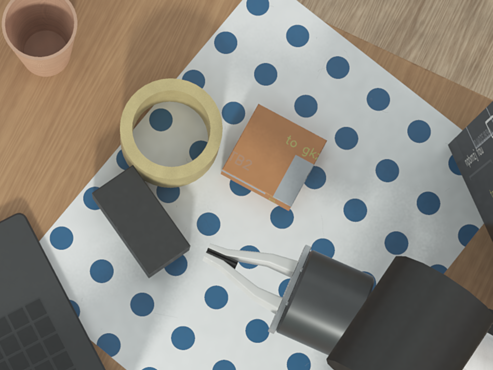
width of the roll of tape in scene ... 10 centimetres
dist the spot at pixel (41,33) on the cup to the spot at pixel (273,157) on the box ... 27 centimetres
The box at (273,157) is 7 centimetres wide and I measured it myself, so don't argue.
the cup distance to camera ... 138 centimetres
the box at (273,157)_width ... 7 centimetres
